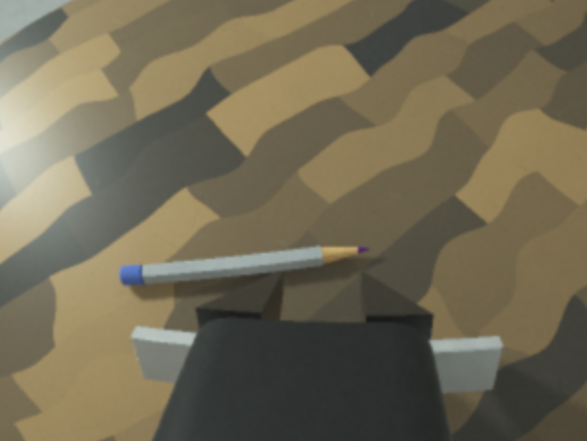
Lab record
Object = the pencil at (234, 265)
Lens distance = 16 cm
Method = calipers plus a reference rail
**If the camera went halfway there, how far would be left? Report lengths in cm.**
That would be 8 cm.

